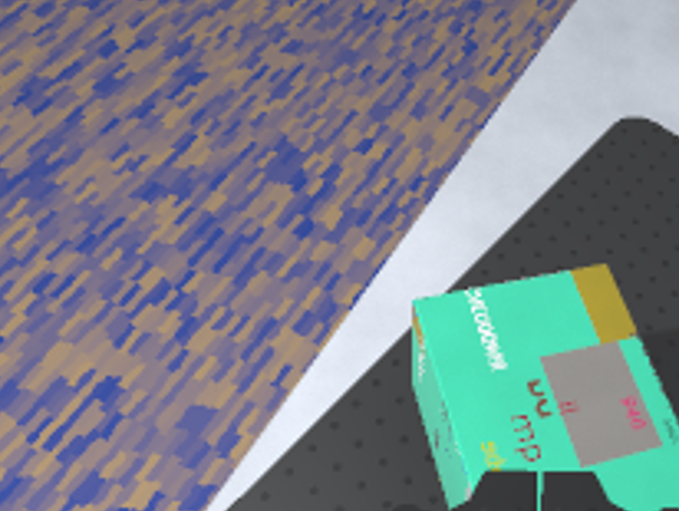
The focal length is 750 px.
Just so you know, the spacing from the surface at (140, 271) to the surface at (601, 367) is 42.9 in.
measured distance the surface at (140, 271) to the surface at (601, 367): 42.9 in
